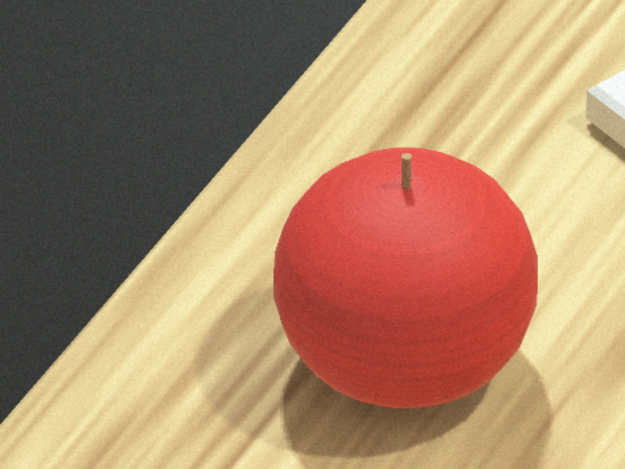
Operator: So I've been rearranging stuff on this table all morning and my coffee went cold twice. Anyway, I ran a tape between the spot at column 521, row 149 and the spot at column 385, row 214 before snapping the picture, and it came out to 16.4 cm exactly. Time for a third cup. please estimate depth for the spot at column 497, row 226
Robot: 163.4 cm
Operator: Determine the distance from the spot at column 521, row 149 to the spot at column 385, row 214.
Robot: 16.4 cm
